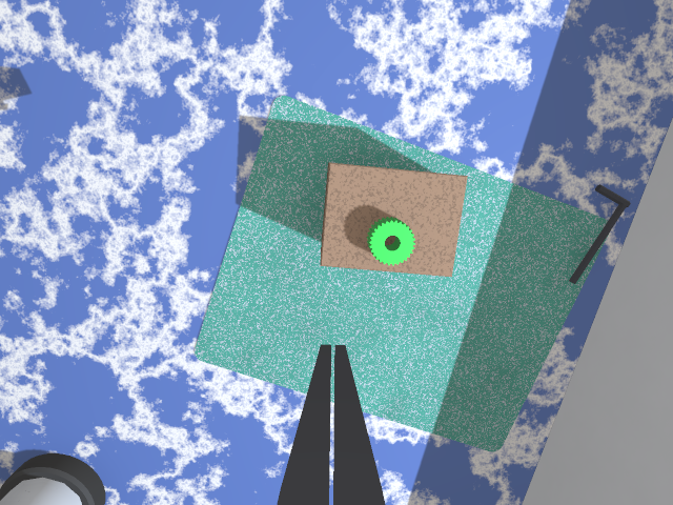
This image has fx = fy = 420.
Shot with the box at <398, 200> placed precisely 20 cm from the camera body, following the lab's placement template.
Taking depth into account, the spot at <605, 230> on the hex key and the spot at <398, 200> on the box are 16 cm apart.
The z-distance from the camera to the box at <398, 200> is 20 cm.
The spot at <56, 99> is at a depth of 25 cm.
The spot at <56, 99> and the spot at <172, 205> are 9 cm apart.
